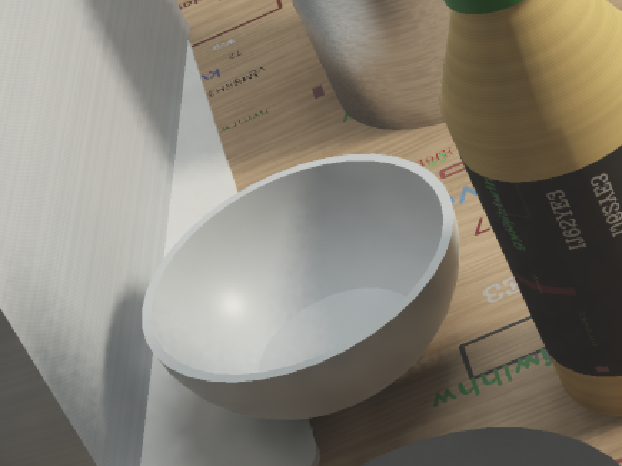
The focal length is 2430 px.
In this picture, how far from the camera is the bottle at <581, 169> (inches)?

23.4 inches

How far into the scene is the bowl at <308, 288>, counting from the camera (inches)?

28.6 inches

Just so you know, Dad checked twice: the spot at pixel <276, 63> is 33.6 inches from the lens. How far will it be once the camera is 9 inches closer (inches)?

24.6 inches

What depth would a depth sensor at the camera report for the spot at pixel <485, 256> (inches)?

28.4 inches

